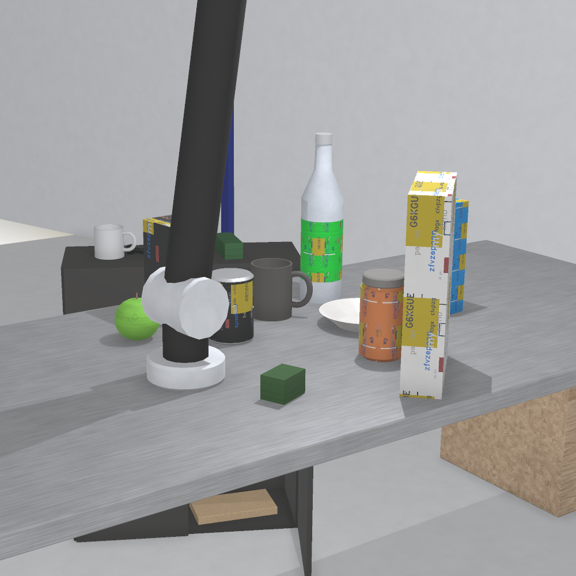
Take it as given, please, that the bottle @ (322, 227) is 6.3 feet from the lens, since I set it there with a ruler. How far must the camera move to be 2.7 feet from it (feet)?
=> 3.6
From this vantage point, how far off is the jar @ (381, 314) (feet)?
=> 5.4
